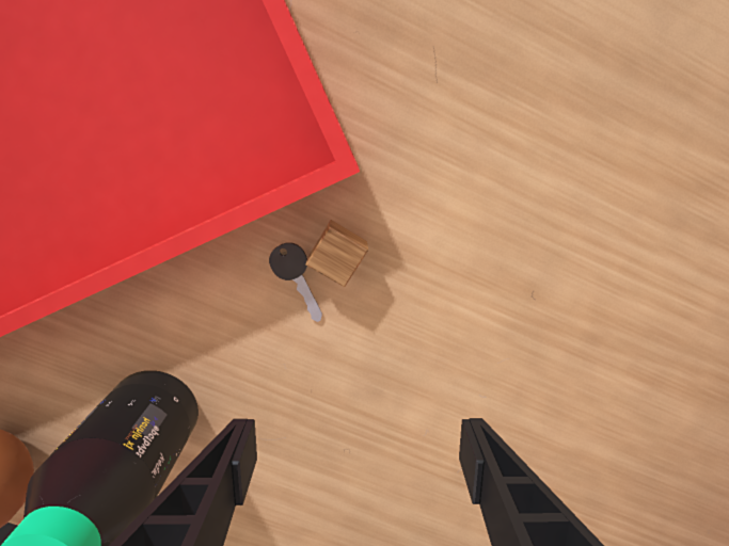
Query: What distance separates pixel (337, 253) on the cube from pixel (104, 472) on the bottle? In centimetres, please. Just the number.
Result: 13.1
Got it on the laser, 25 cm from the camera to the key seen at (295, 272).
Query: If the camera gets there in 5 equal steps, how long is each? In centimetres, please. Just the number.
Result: 5
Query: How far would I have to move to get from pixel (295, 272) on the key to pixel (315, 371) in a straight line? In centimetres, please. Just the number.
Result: 5.8
